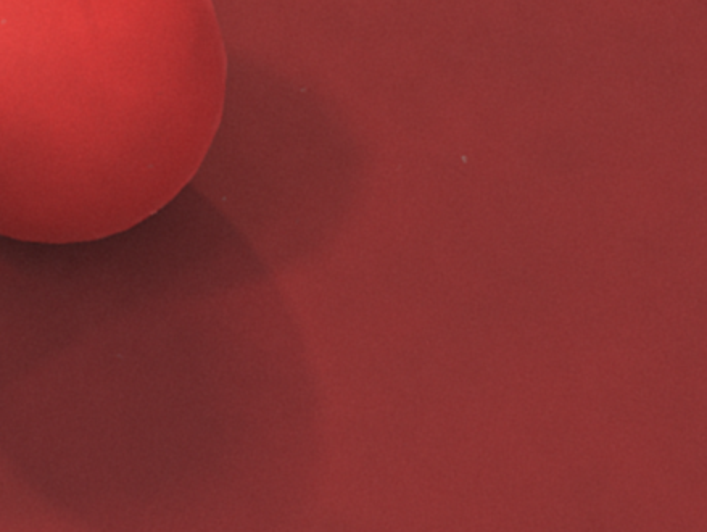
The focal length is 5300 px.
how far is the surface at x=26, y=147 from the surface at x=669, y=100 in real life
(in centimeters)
17.5
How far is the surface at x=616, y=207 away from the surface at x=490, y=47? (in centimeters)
5.6
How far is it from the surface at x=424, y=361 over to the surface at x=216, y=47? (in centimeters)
8.4
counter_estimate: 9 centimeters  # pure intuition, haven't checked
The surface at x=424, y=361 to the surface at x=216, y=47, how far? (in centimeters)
8.4
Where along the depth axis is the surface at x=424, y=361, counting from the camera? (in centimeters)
117.9
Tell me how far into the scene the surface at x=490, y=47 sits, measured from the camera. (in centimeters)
124.9
